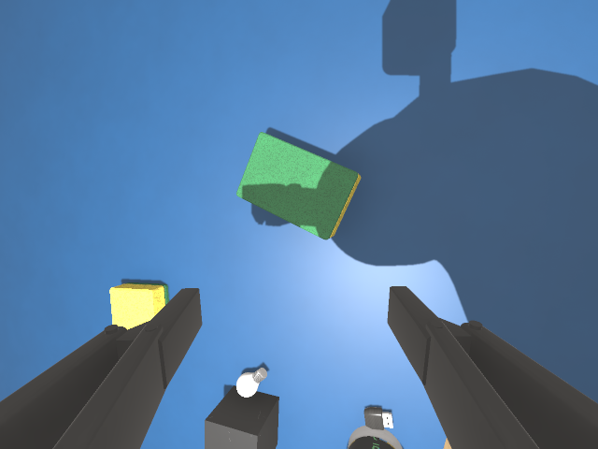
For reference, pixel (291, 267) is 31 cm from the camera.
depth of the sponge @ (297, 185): 27 cm
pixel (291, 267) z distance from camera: 31 cm
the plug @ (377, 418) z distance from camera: 29 cm
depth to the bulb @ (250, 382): 31 cm
